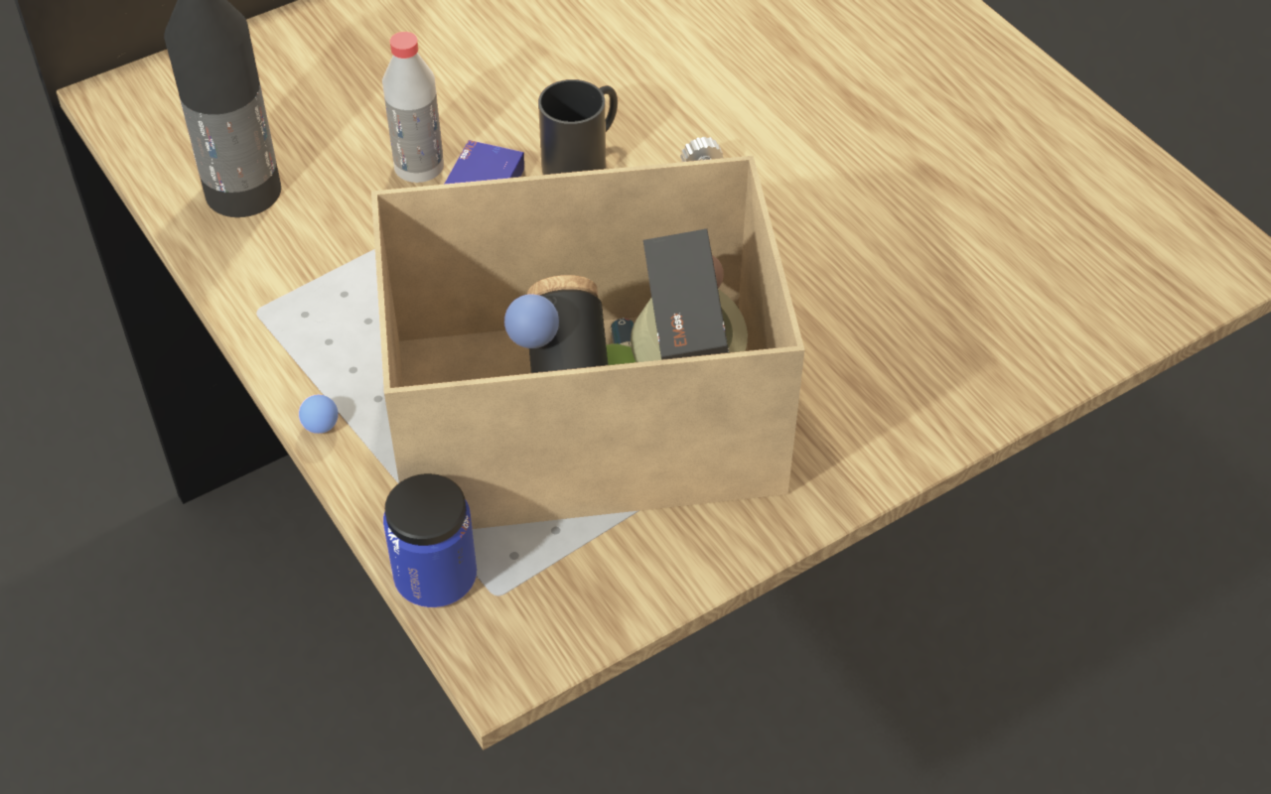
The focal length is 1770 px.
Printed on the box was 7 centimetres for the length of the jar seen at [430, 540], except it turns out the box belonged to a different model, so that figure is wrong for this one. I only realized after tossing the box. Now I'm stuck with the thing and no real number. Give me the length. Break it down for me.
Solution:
Depth ≈ 165.4 cm
Edge pixels: (418, 474), (442, 606)
Size in the image = sqrt((442 - 418)^2 + (606 - 474)^2) = 134 px
Physical size = depth * size in the image / focal length = 165.4 * 134 / 1770 = 12.5 cm
